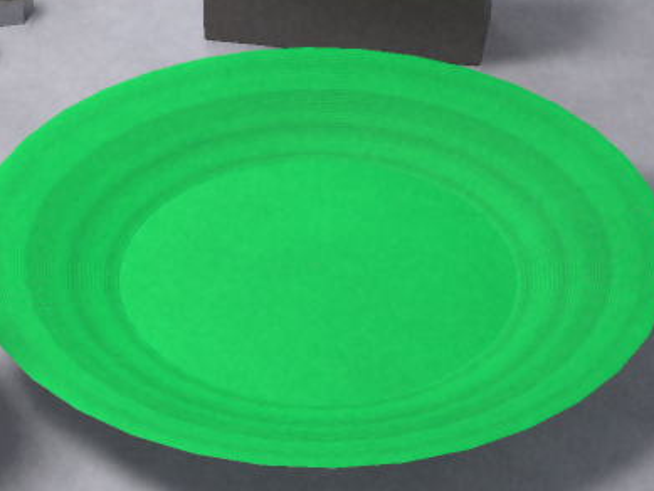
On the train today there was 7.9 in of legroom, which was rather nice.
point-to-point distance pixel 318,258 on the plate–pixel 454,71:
4.4 in.
